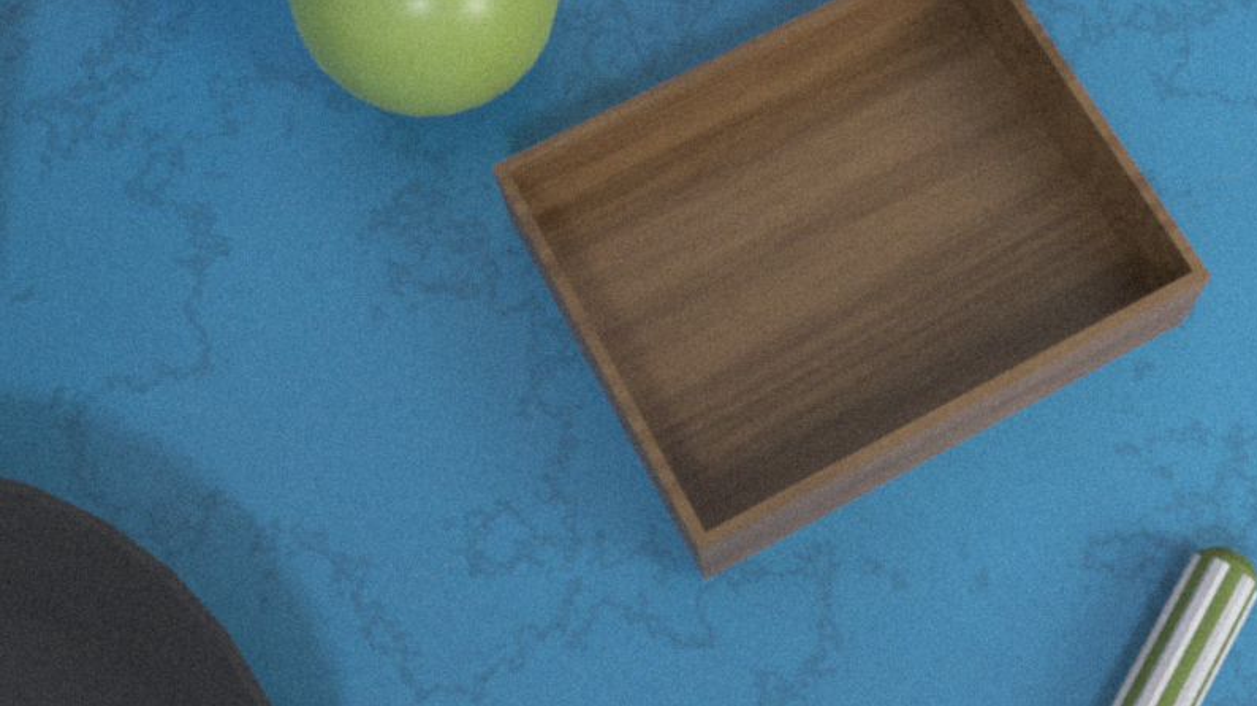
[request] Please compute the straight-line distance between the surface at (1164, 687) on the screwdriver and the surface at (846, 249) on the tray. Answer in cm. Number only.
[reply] 14.5
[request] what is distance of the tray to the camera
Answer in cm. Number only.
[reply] 51
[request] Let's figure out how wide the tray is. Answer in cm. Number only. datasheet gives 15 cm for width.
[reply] 15
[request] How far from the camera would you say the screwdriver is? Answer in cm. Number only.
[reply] 45.2
